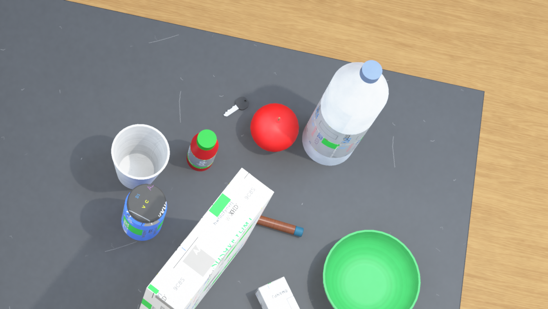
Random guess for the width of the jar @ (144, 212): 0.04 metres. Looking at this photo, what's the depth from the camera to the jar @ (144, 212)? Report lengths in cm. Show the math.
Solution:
Real span ≈ 6.2 cm
Edges: (124, 207), (164, 217)
Apparent span = √((164 − 124)² + (217 − 207)²) = 41 px
Focal length ≈ 1330 px
Distance = focal length × real span / apparent span = 1330 × 6.2 / 41 = 201.1 cm
